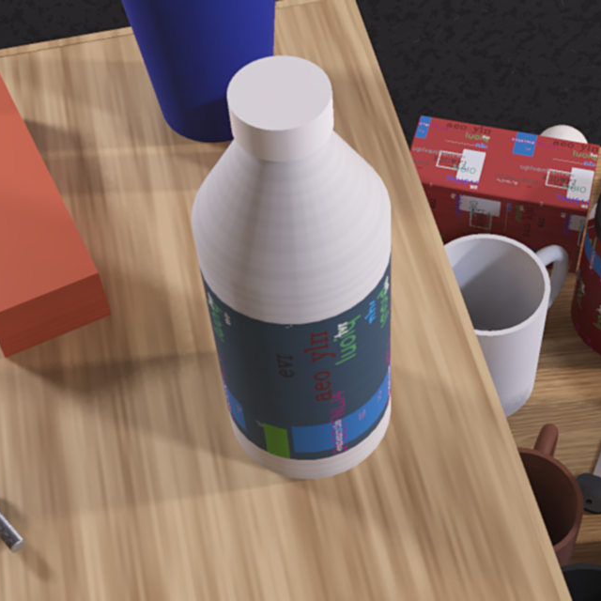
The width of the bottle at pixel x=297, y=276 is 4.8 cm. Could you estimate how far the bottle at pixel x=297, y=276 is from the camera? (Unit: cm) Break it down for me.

Actual size ≈ 4.8 cm, as given
Opposite edges: (200, 267), (390, 267)
Size in pixels = 390 − 200 = 190 px
Focal length ≈ 1250 px
Distance from the camera = focal length × actual size ÷ size in pixels = 1250 × 4.8 ÷ 190 = 31.6 cm
